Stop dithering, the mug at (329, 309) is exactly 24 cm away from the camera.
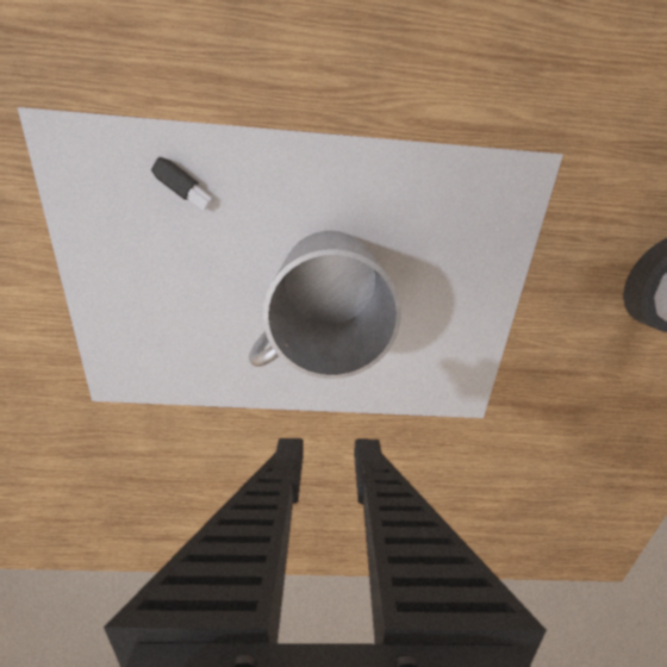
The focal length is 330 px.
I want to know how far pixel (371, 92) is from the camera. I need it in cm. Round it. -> 19
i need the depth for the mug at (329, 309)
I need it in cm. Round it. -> 24
